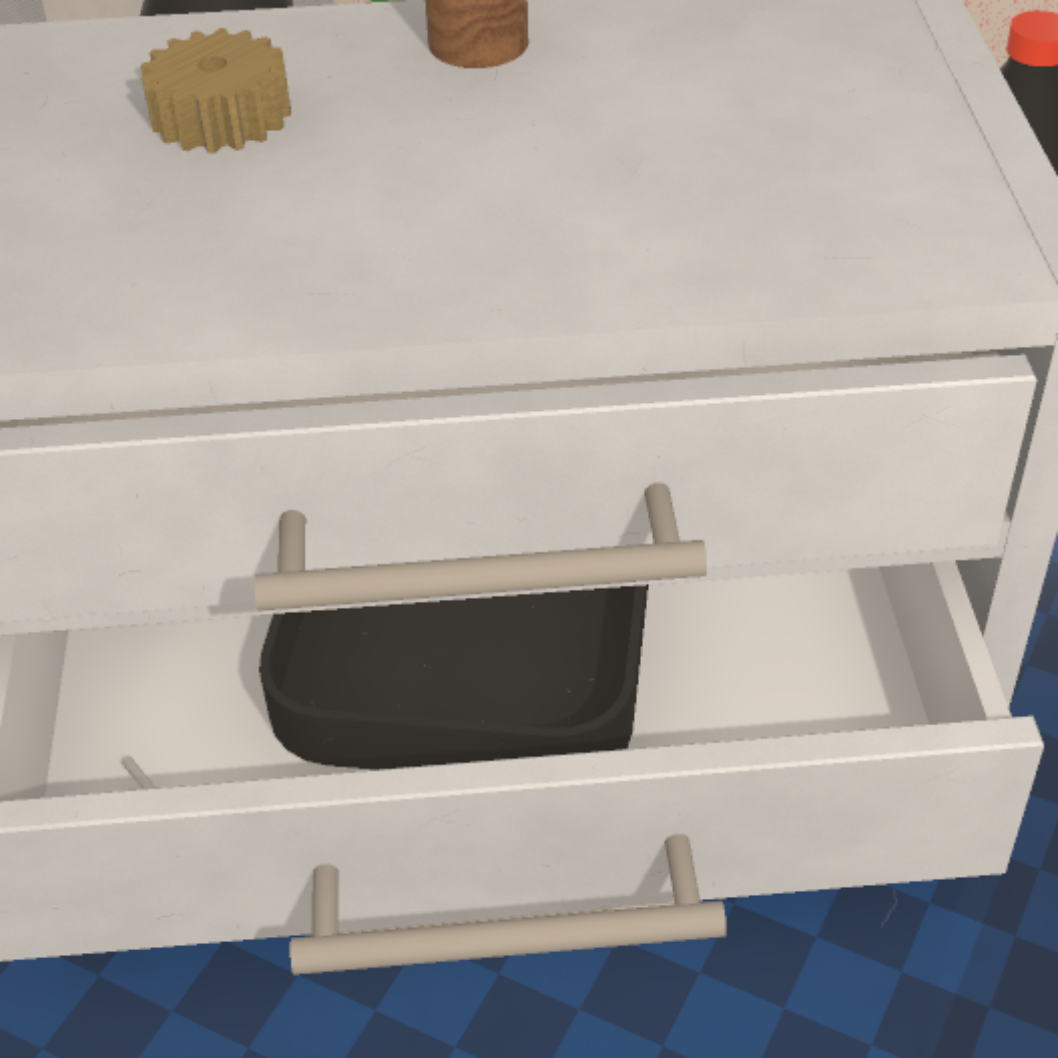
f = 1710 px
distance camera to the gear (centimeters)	55.9
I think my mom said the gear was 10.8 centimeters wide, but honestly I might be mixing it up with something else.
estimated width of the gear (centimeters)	4.6
